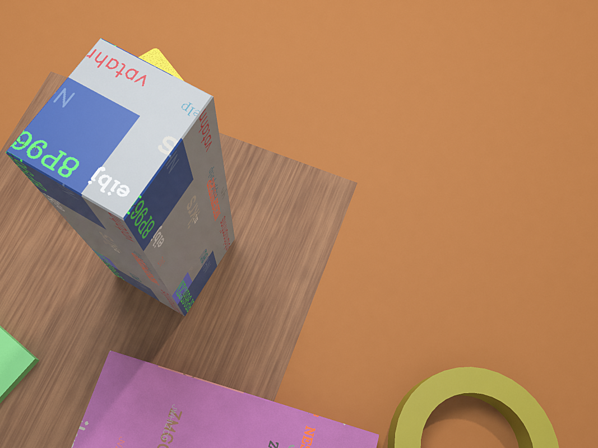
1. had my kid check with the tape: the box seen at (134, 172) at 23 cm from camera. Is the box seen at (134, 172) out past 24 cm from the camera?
nope
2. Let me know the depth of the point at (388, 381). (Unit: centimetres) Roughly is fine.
around 39 cm
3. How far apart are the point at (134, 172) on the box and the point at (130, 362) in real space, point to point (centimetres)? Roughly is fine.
around 18 cm
